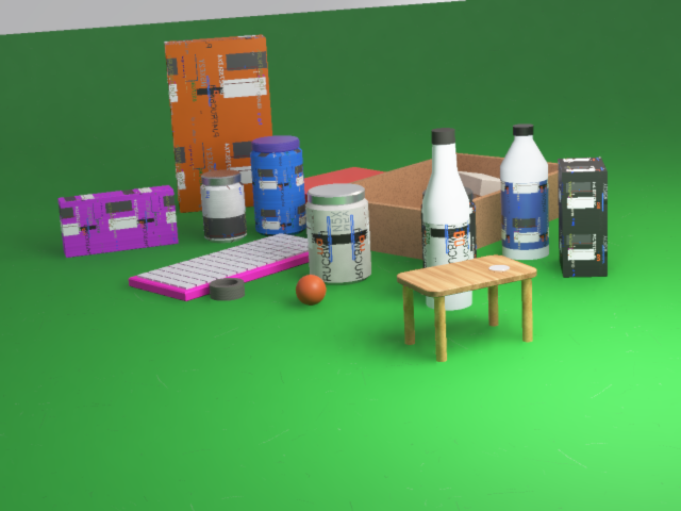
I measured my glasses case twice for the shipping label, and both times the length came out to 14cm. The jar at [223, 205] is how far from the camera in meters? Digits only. 2.08
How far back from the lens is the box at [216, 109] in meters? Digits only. 2.29
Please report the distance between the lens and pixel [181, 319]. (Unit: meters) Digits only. 1.72
